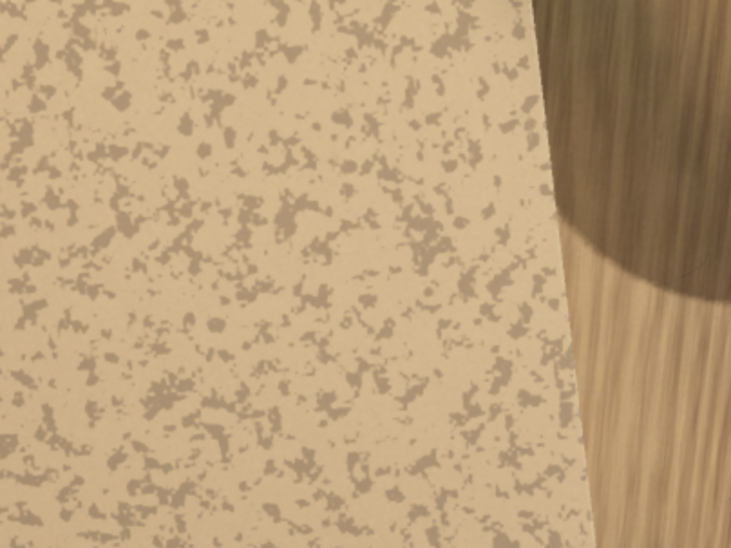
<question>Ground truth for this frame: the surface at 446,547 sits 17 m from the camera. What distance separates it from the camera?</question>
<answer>It looks closer to 16.6 cm, so I'd double-check that 17 m.</answer>
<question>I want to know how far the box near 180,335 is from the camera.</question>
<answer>The box near 180,335 sits about 15.8 cm away.</answer>
